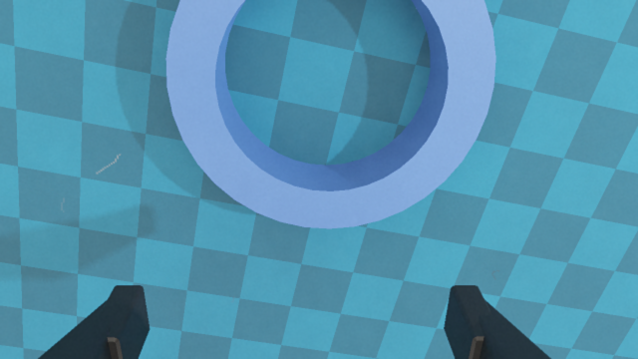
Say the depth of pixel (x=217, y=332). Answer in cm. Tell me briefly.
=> I'd estimate 23.4 cm.
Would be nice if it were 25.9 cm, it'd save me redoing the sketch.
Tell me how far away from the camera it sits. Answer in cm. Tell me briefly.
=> About 23.4 cm.
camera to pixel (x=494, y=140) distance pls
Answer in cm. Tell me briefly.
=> Around 19.8 cm.
